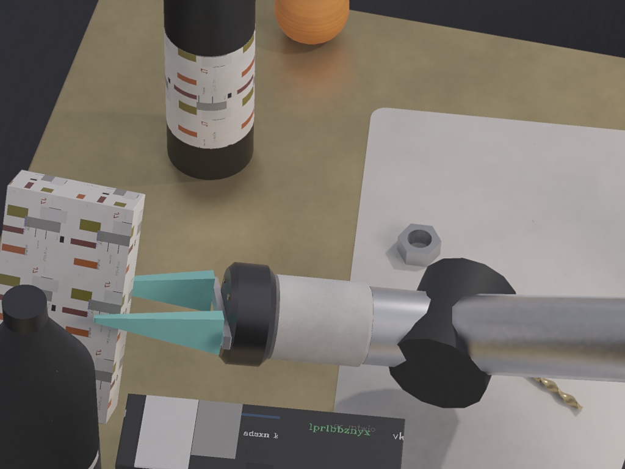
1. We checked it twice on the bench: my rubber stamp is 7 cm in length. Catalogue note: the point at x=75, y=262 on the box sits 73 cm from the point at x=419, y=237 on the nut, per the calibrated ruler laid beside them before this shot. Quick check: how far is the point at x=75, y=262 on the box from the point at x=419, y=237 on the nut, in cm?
73 cm
